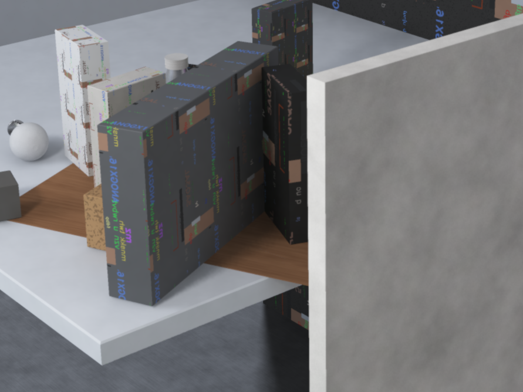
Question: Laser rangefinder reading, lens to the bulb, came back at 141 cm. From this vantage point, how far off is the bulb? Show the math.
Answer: Depth ≈ 141.0 cm (given)
No estimate is needed, so the answer is 141.0 cm.
